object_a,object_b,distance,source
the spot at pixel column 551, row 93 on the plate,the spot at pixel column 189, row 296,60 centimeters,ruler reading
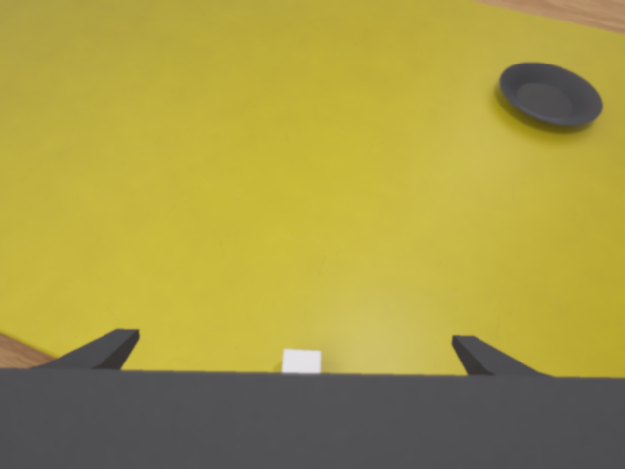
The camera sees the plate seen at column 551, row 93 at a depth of 59 centimeters.
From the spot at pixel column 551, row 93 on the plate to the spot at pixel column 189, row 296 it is 60 centimeters.
